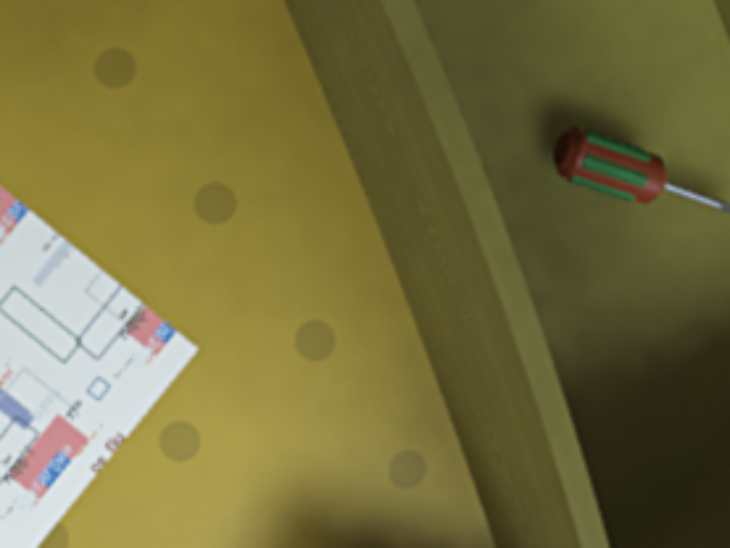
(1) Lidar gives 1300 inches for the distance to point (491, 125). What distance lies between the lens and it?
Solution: 1300 inches can't be right. It looks like about 11.7 inches.
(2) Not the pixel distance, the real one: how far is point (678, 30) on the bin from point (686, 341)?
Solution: 4.7 inches.
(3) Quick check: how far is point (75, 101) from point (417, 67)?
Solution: 4.9 inches.
